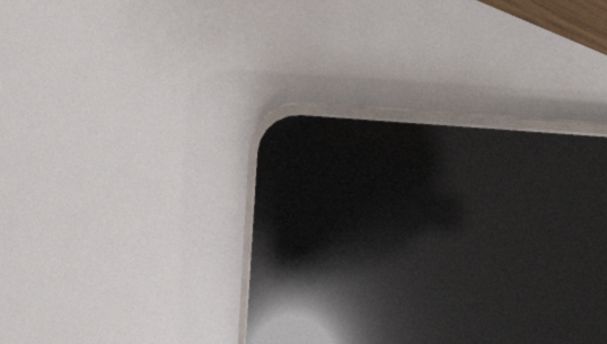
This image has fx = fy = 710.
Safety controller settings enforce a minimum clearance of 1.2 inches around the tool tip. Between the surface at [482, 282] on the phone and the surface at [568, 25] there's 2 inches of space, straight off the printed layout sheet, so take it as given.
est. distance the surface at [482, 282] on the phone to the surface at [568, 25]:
2 inches.
